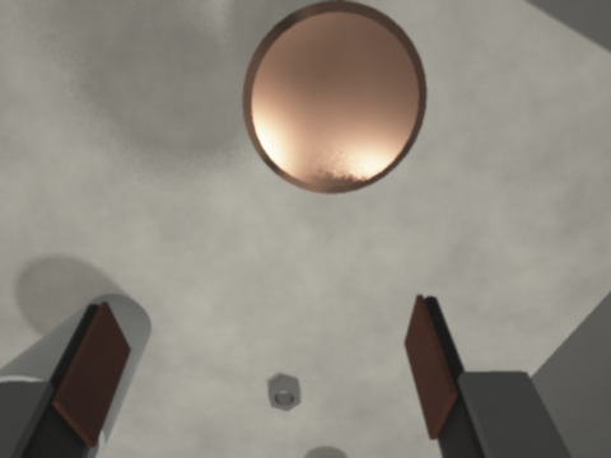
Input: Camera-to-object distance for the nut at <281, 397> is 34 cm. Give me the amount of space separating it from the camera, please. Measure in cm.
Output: 34 cm
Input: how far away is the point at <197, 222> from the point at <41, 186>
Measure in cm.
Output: 12 cm
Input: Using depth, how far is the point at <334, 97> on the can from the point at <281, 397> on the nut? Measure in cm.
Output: 29 cm
